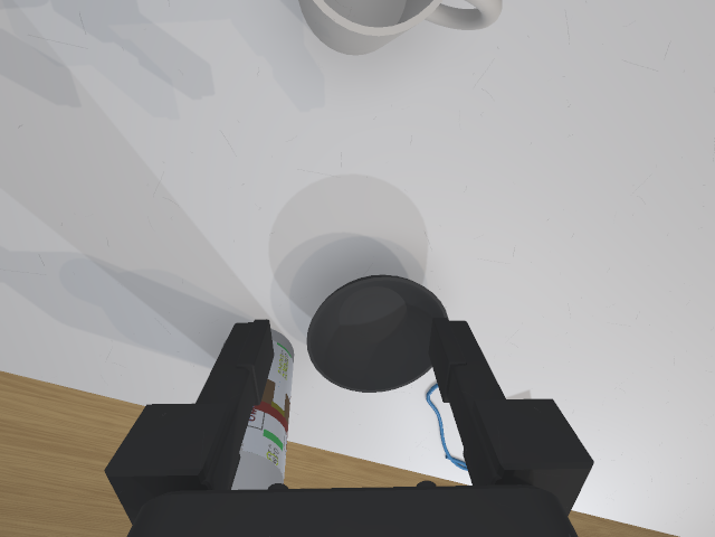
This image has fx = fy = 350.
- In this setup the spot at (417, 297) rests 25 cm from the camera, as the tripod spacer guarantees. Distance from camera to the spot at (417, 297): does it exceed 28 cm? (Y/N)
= N.
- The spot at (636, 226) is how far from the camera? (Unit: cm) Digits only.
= 26
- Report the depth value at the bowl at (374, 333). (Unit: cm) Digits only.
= 27
